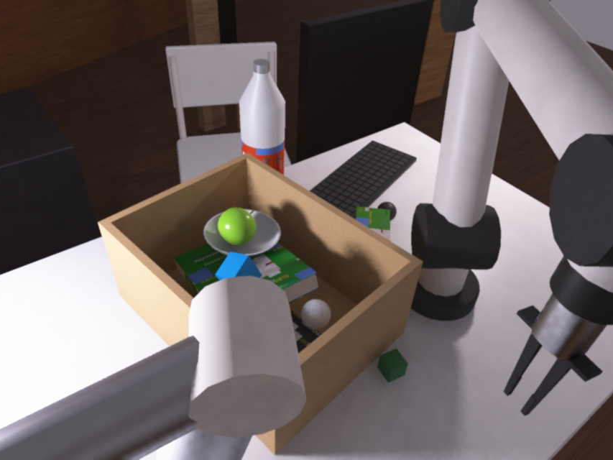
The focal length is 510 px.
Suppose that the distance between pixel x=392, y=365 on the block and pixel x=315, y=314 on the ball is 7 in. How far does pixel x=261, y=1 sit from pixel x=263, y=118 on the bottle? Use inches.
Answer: 212.4
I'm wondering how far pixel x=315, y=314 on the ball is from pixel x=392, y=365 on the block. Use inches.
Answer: 7
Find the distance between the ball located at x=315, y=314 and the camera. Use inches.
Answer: 34.1
